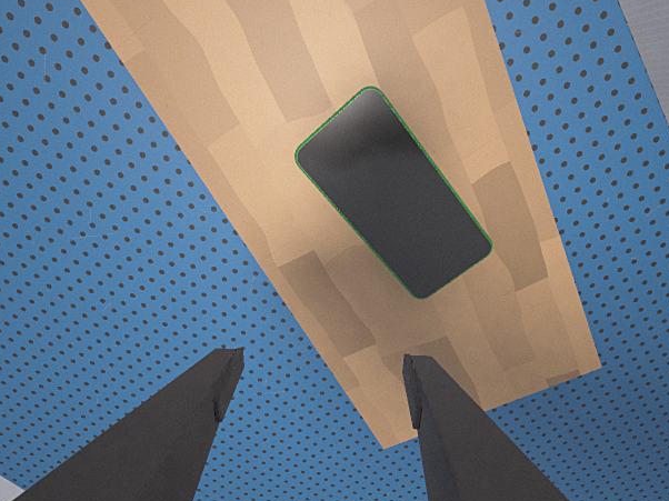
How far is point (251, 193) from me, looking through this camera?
11 in
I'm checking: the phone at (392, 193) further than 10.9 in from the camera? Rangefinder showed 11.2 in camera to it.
Yep
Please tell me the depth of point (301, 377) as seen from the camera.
14.4 in
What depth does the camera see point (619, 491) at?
16.5 in
